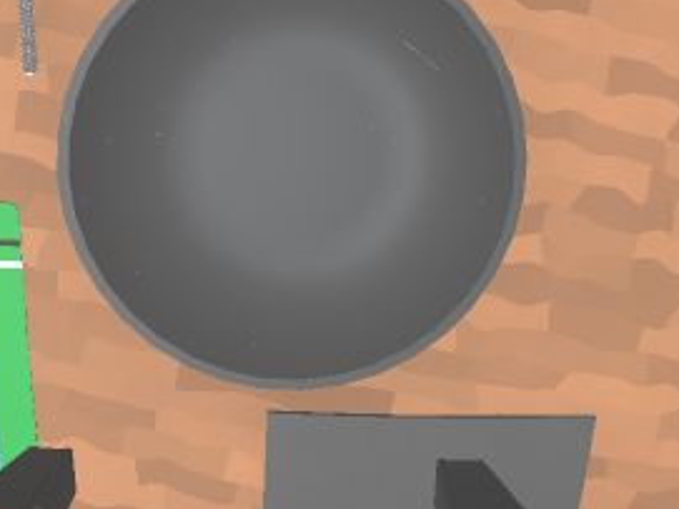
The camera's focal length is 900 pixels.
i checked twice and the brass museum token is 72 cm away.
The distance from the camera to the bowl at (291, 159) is 23 cm.
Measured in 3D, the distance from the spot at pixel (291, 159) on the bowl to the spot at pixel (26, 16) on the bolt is 8 cm.
